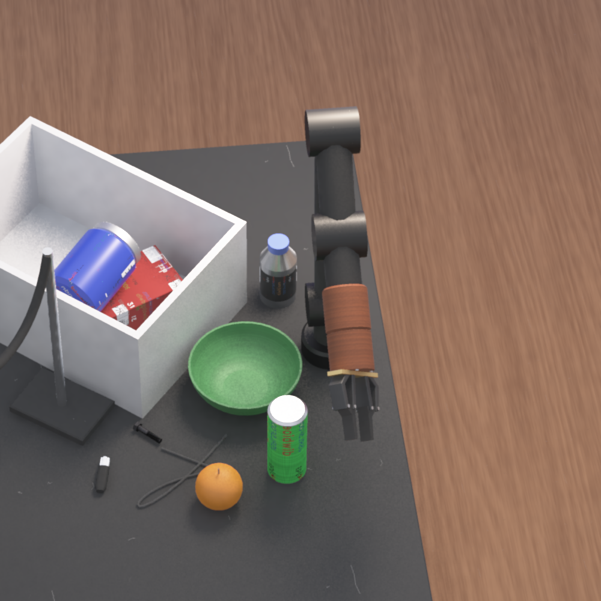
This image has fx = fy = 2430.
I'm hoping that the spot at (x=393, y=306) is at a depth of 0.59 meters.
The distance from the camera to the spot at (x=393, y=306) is 4.44 meters.
